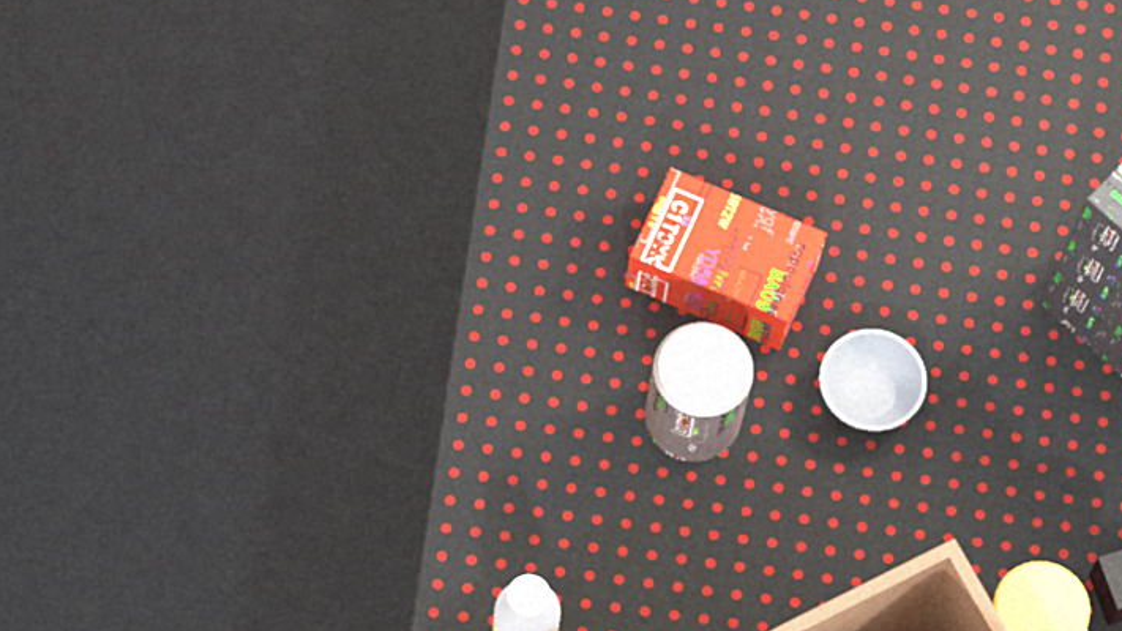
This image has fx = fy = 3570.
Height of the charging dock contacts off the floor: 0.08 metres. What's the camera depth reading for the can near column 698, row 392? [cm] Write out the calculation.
Actual size ≈ 7.1 cm
Edge pixels: (651, 383), (746, 400)
Apparent size = sqrt((746 - 651)^2 + (400 - 383)^2) = 97 px
Distance from the camera = focal length * actual size / apparent size = 3570 * 7.1 / 97 = 261.3 cm
